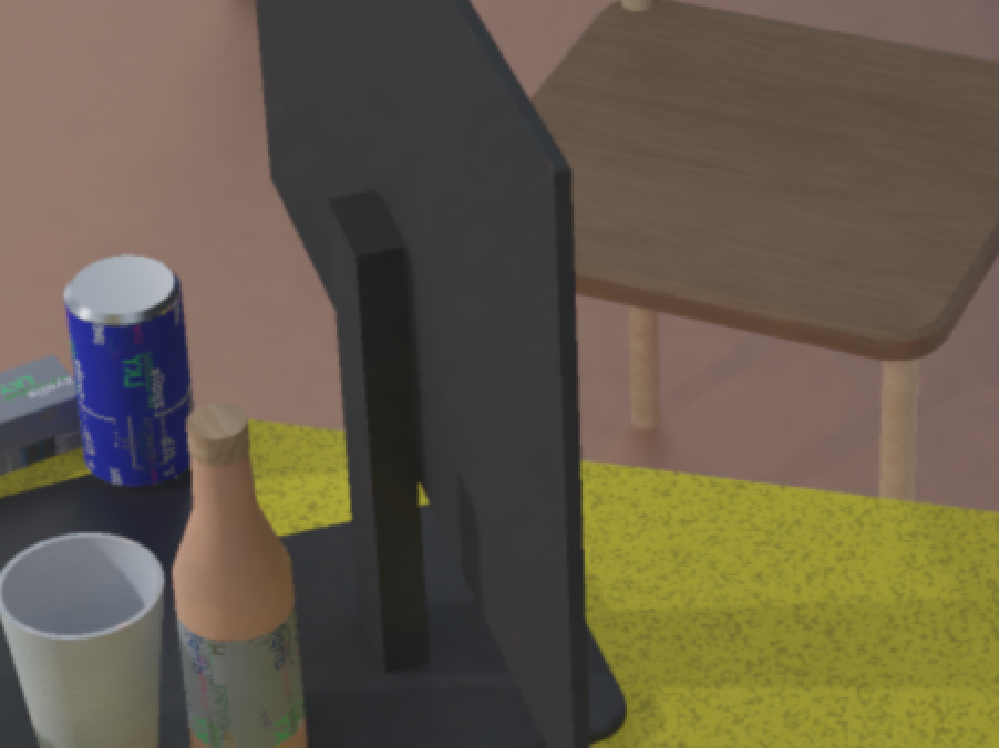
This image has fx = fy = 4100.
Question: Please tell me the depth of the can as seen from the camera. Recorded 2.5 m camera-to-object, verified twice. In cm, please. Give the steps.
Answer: Depth: about 250.0 cm (given)
No estimate is needed, so the answer is 250.0 cm.
